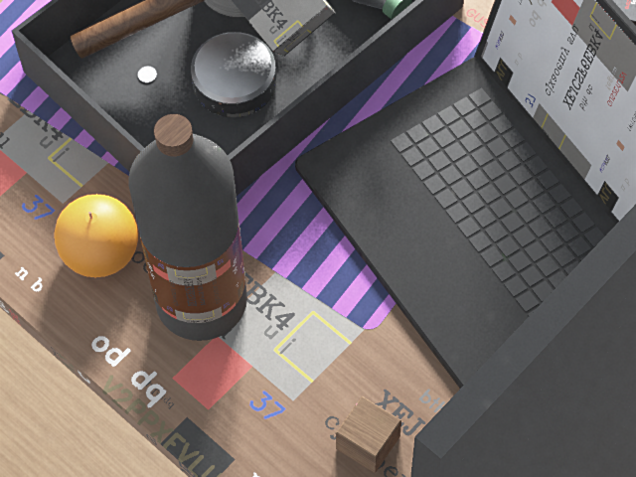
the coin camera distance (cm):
177
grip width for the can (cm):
8
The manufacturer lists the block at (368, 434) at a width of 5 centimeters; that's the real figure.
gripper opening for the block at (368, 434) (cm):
5
